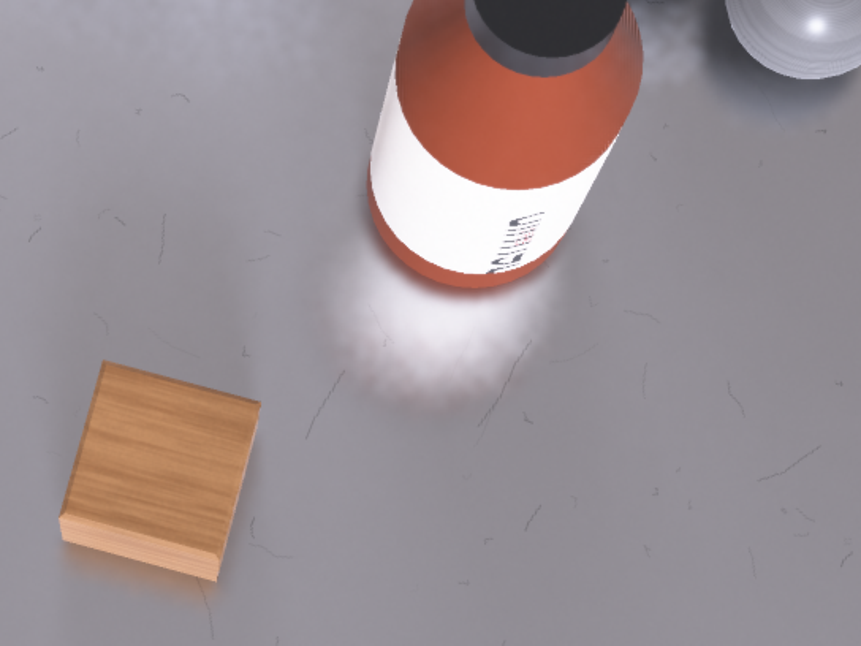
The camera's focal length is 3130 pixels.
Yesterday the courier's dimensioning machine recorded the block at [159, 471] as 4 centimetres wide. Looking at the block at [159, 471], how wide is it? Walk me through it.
True size ≈ 4.0 cm, as given
No estimate is needed, so the answer is 4.0 cm.
